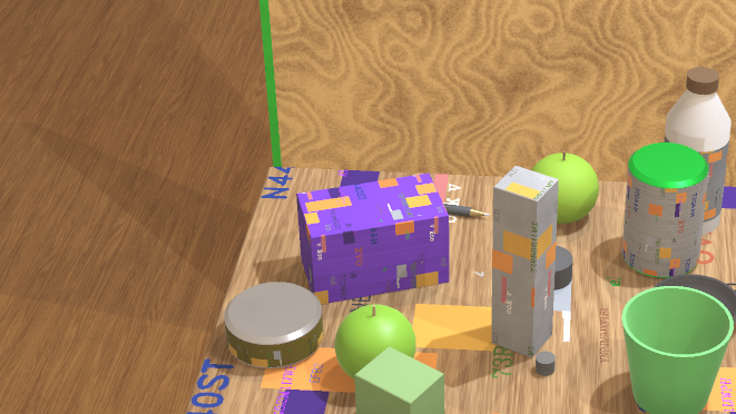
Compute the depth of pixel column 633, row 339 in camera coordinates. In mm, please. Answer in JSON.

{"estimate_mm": 1199}

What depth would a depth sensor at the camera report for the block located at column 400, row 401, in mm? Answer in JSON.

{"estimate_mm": 1187}

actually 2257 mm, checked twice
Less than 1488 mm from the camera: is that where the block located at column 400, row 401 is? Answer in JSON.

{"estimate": false}

